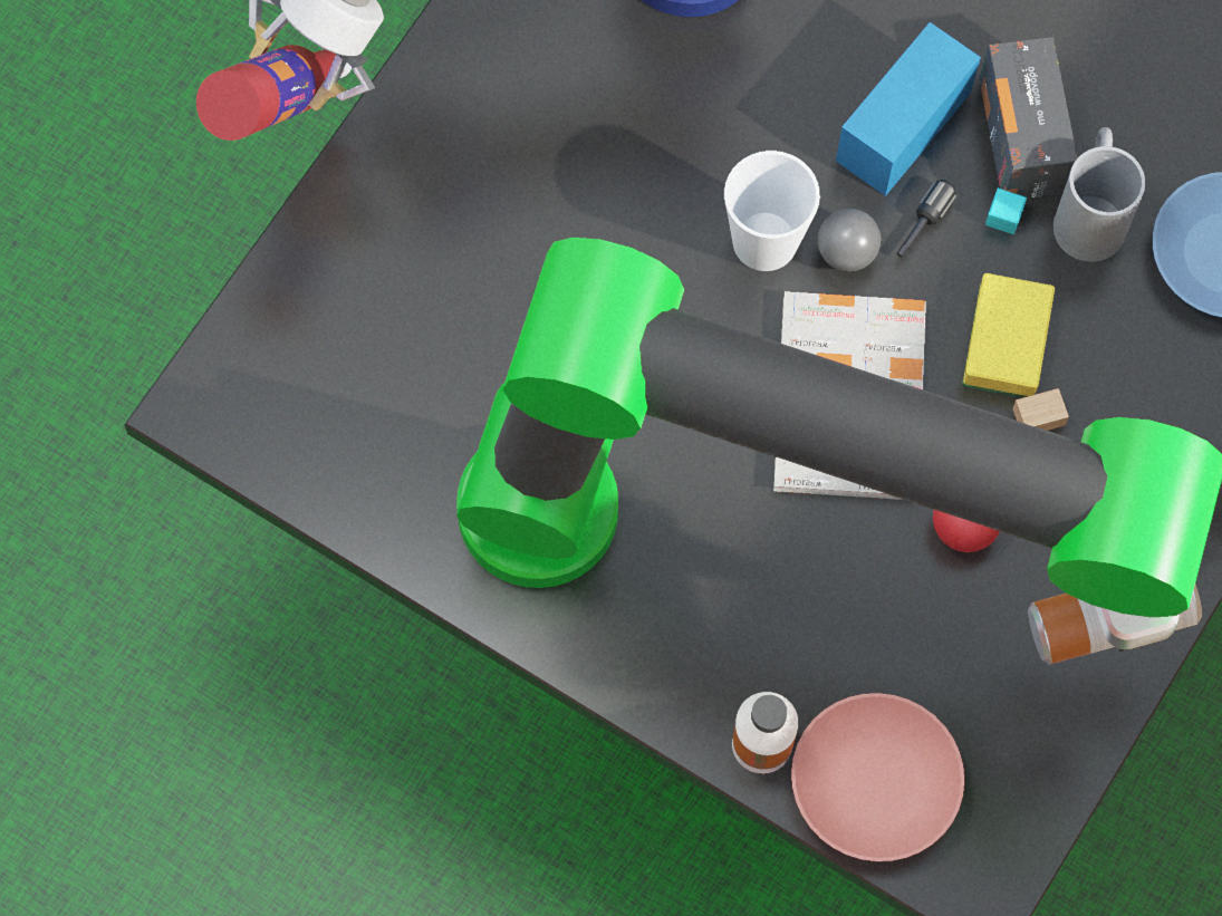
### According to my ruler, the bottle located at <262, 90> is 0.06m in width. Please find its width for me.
0.06m

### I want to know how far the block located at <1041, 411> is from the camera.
~3.14m

